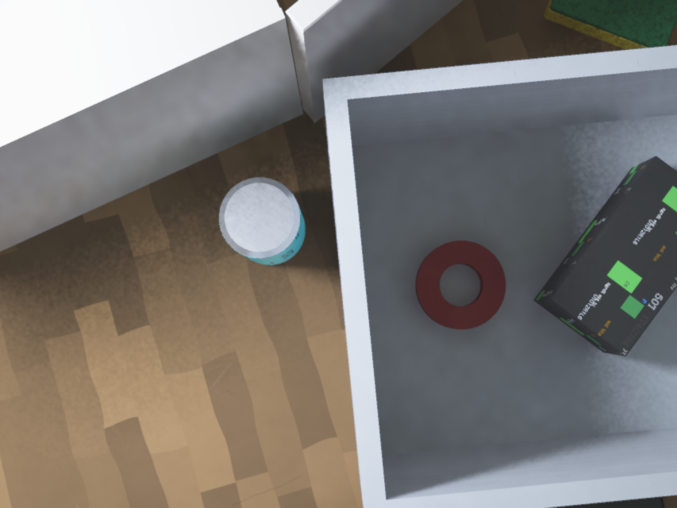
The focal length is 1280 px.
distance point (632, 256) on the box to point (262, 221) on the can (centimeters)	26
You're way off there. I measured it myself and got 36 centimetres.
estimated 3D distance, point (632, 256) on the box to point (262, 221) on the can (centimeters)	36
